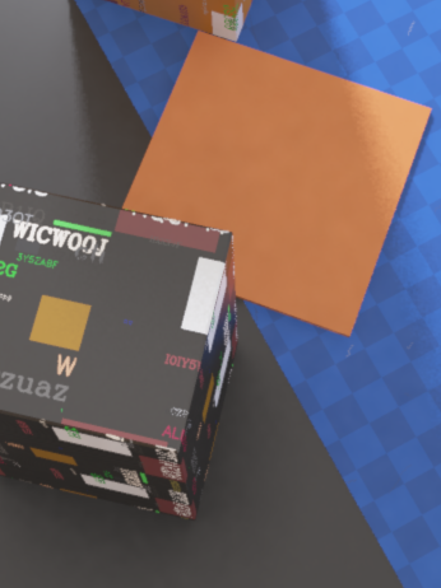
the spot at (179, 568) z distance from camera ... 55 centimeters
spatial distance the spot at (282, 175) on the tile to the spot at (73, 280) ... 16.3 centimeters
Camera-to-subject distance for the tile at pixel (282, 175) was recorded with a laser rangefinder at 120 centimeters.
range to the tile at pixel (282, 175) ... 120 centimeters
